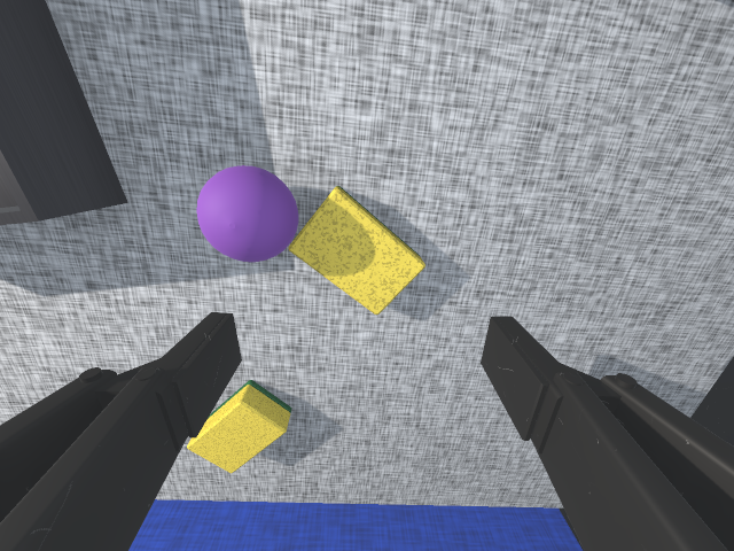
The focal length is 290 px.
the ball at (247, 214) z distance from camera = 17.6 cm.
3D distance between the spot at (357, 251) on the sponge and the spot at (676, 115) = 26.7 cm.
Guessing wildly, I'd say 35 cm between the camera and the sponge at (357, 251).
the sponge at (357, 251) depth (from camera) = 22.9 cm.
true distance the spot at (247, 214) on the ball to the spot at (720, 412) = 249.9 cm.
